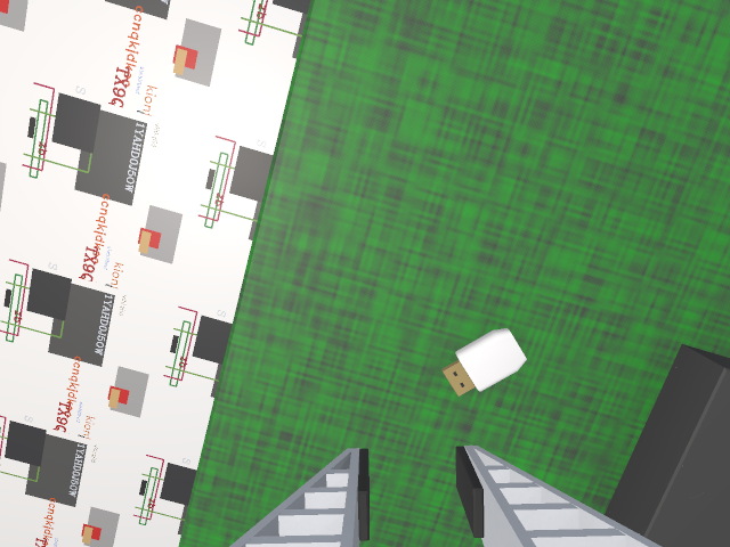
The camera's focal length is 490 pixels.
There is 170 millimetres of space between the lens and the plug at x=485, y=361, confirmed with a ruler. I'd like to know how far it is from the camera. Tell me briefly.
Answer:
170 millimetres.
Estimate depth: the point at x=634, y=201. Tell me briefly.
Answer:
164 millimetres from the camera.
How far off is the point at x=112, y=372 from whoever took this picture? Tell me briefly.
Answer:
821 millimetres.
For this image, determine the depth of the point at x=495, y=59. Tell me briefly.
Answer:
The depth is 156 millimetres.
